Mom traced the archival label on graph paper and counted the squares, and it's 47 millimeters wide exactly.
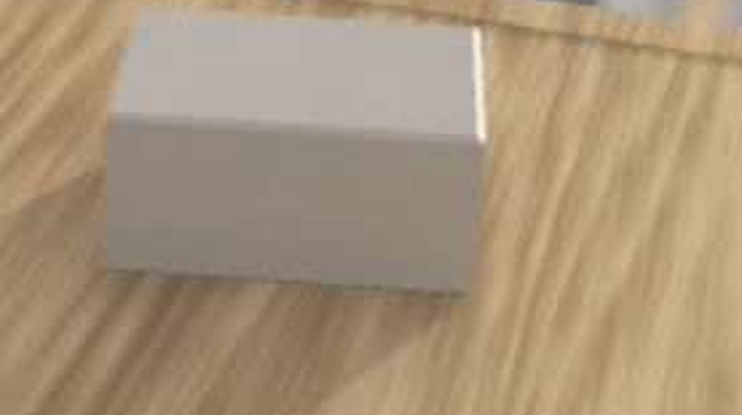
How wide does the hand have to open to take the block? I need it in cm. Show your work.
Distance from the camera ~ 26.0 cm
Edge pixels: (106, 136), (480, 161)
Size in pixels = sqrt((480 - 106)**2 + (161 - 136)**2) = 375 px
Focal length ~ 2180 px
Physical size = distance from the camera * size in pixels / focal length = 26.0 * 375 / 2180 = 4.5 cm
